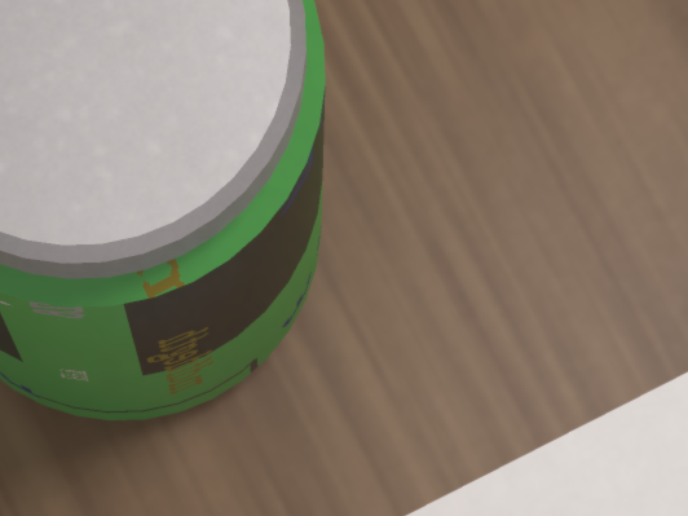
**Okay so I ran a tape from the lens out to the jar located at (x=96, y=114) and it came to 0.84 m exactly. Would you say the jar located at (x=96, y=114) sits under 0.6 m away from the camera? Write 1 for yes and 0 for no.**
0

